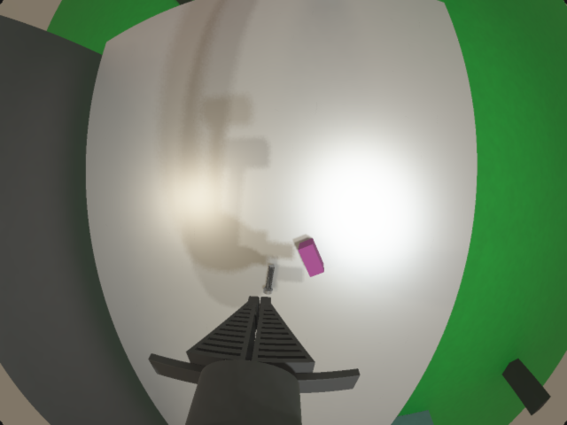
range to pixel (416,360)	26.7 cm
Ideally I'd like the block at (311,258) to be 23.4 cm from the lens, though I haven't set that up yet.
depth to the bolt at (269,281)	26.7 cm
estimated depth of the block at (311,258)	23.7 cm
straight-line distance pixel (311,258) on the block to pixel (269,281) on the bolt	6.8 cm
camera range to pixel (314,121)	24 cm
